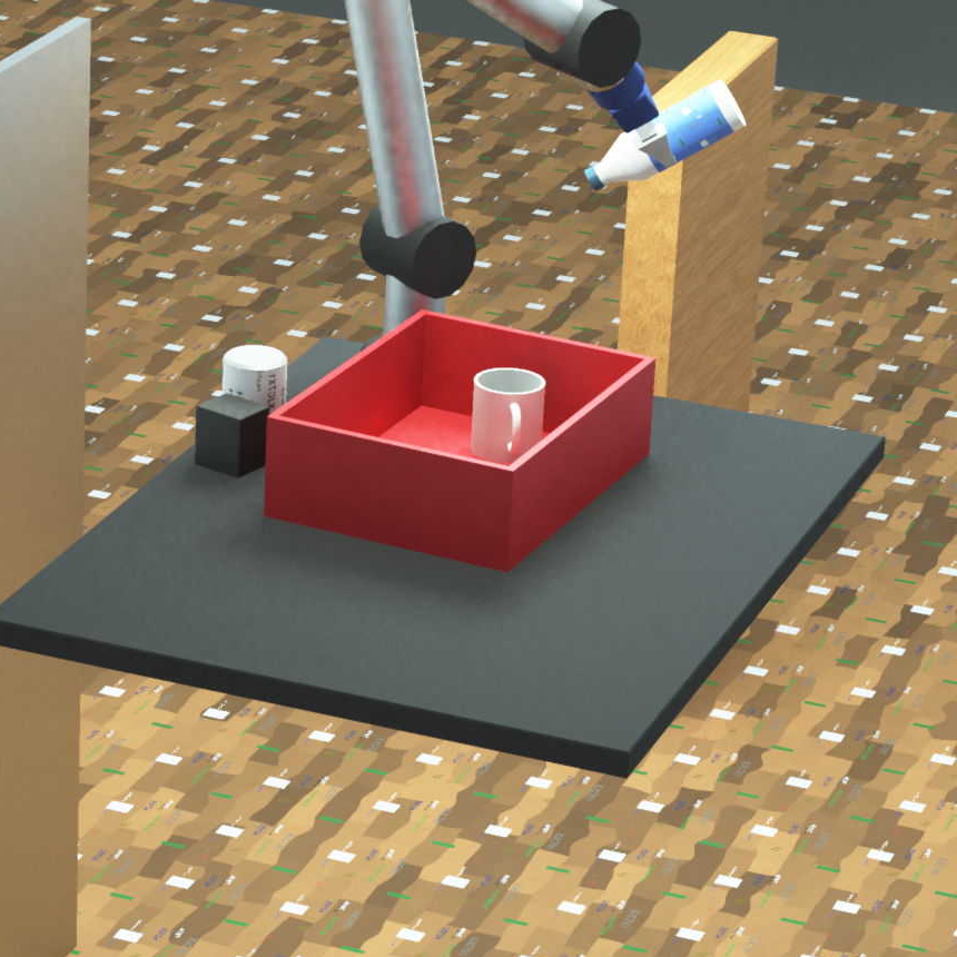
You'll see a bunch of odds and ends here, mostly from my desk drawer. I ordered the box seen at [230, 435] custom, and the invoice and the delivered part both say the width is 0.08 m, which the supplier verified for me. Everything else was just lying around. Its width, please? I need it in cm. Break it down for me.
Real size ≈ 8.0 cm (given)
No estimate is needed, so the answer is 8.0 cm.
